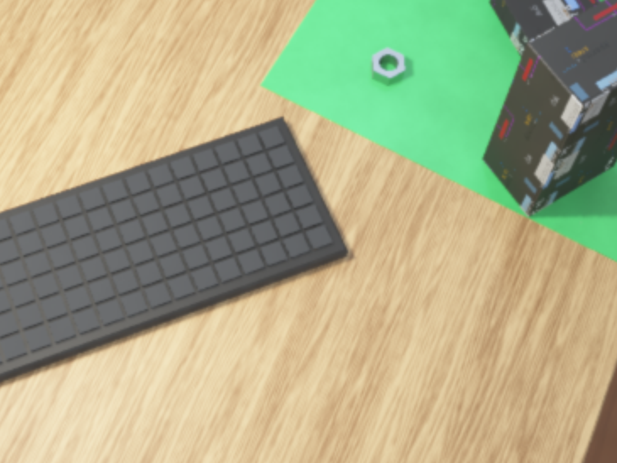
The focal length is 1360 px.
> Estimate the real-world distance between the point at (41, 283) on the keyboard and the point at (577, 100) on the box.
0.414 m
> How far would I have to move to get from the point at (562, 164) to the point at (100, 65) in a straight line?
0.387 m
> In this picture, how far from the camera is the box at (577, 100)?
0.94 m
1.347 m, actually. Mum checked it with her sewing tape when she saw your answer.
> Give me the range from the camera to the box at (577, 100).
1.347 m
